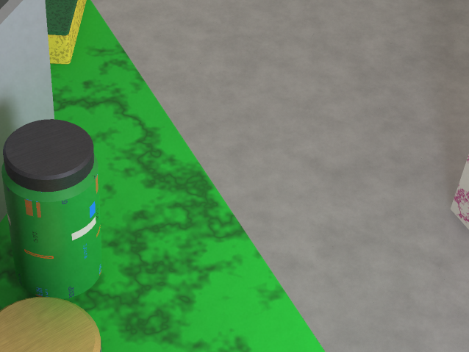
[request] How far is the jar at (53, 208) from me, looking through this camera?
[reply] 65.5 centimetres
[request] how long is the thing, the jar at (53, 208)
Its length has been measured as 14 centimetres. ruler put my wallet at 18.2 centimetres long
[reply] 14 centimetres
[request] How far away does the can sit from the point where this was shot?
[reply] 68.4 centimetres
